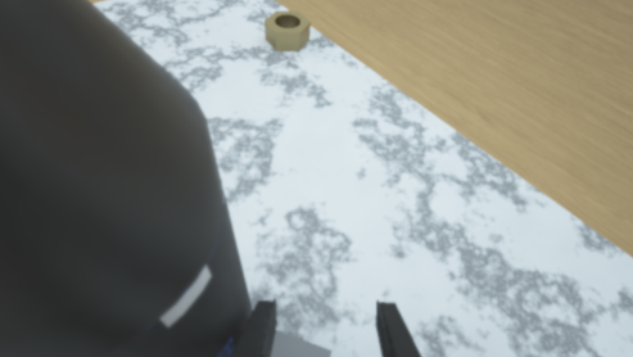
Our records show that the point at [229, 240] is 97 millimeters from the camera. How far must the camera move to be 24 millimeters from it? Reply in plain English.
It works out to 73 millimeters.
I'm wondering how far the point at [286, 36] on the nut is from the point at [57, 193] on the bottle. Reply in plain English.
It comes to 318 millimeters.
